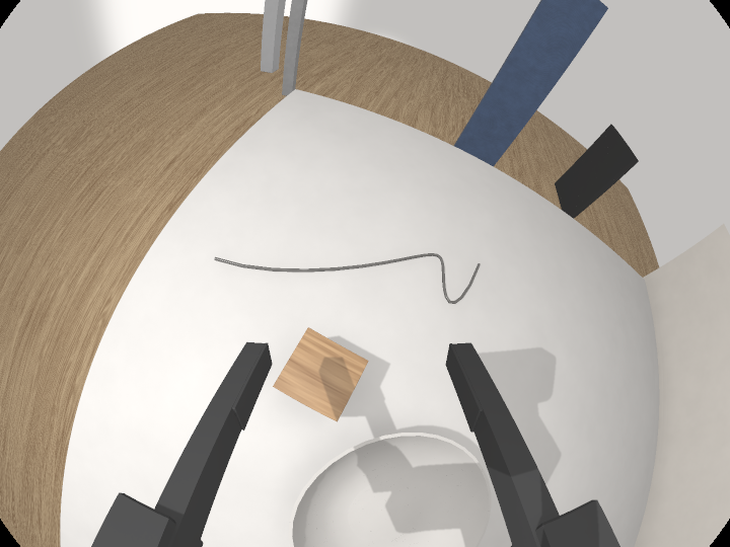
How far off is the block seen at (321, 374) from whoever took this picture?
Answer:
roughly 19.5 centimetres
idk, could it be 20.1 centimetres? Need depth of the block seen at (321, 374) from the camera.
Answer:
roughly 19.5 centimetres
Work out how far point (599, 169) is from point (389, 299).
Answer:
roughly 241 centimetres
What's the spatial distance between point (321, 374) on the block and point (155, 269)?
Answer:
roughly 22.1 centimetres
